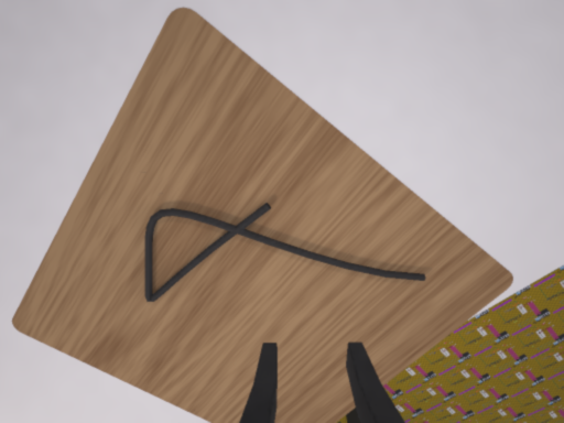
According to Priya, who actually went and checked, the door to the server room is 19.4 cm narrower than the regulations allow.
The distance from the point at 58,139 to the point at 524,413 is 219.2 cm.
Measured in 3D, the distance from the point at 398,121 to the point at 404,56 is 3.7 cm.
